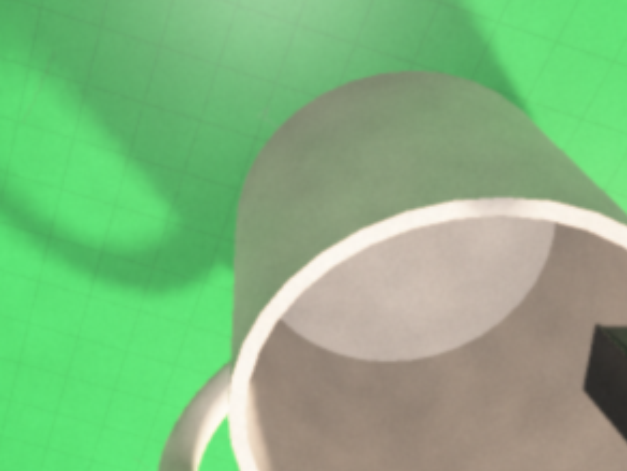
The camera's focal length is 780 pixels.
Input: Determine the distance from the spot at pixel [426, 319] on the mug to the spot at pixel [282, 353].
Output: Close to 4.4 cm.
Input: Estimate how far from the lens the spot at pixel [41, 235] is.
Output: Its depth is about 21 cm.
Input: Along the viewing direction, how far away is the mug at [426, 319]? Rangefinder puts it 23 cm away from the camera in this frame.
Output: No need to estimate: it's 23 cm.
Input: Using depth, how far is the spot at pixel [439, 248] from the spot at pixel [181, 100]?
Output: Straight line: 8 cm.
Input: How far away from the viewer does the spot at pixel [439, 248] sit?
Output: Depth: 22 cm.
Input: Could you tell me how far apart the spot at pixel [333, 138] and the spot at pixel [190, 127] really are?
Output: It comes to 4.9 cm.
